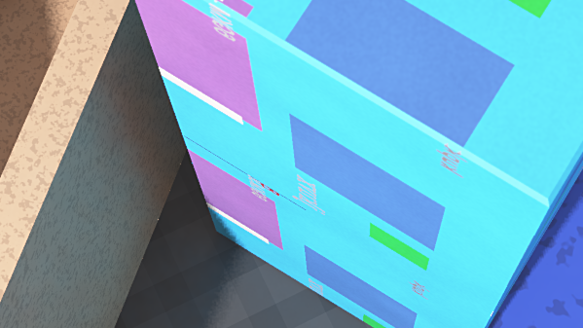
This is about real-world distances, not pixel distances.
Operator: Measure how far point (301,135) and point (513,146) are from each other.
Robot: 2.2 inches
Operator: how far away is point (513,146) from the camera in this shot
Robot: 9.3 inches
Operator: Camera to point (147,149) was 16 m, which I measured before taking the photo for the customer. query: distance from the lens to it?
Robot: I think there's been a mix-up: it looks like 15.7 inches, not 16 m.
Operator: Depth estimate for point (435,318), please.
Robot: 14.6 inches
